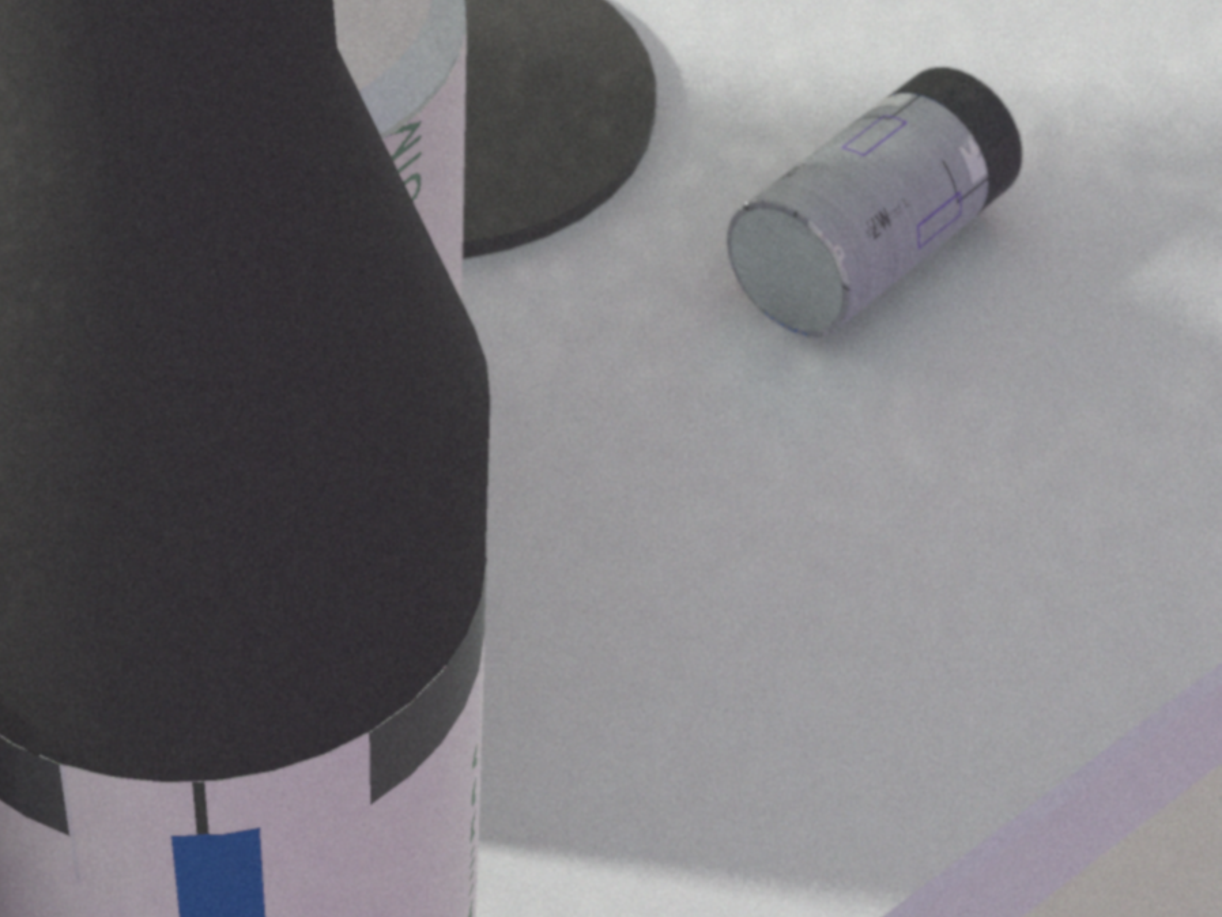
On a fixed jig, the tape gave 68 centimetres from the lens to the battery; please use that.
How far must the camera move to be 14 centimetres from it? 54 centimetres
